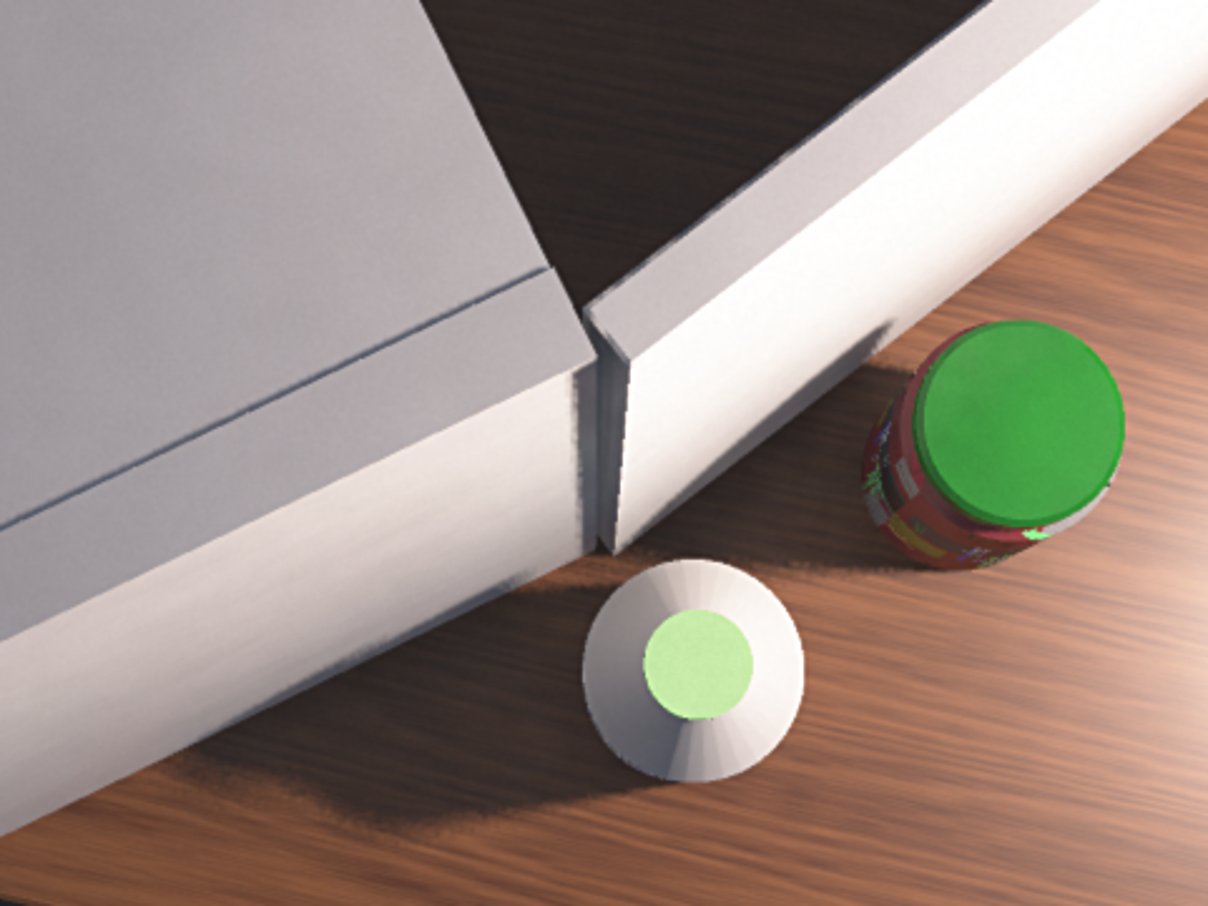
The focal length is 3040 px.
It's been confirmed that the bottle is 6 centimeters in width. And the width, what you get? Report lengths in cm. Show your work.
Physical size ≈ 6.0 cm (given)
So the width is 6.0 cm.
